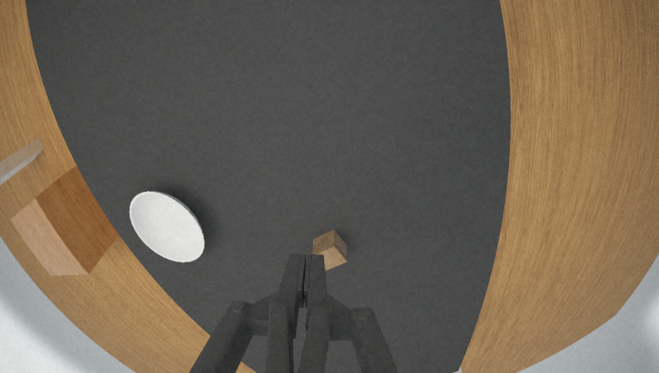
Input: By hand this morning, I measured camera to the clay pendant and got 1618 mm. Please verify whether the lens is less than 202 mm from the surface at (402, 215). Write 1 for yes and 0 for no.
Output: 0
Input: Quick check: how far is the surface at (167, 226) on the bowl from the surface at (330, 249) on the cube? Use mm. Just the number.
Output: 227
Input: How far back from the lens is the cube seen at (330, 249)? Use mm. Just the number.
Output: 293
